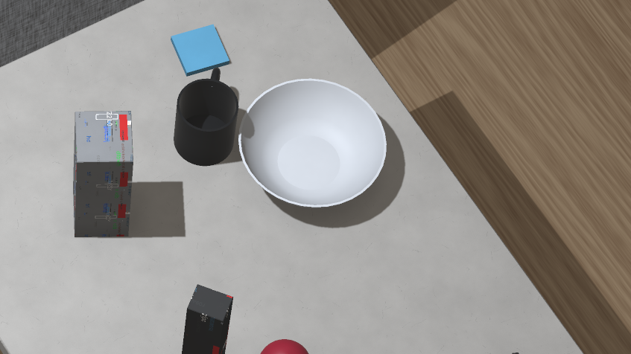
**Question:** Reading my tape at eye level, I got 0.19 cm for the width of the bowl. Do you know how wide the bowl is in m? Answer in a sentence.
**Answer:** I think there's been a mix-up: it looks like 0.19 meters, not 0.19 cm.

